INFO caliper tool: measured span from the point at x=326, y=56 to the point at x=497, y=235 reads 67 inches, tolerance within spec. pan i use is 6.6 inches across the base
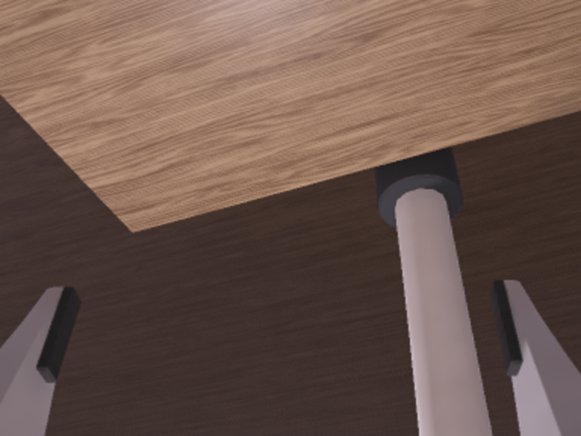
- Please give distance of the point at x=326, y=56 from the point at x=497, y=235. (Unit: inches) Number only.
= 67
